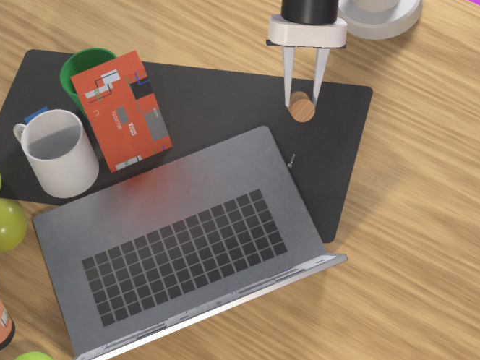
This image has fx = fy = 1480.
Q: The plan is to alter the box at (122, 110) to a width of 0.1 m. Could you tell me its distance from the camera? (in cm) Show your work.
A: True size ≈ 9.4 cm
Opposite edges: (91, 124), (154, 97)
Apparent size = √((154 - 91)² + (124 - 97)²) = 69 px
Depth = focal length · true size / apparent size = 1480 · 9.4 / 69 = 201.6 cm
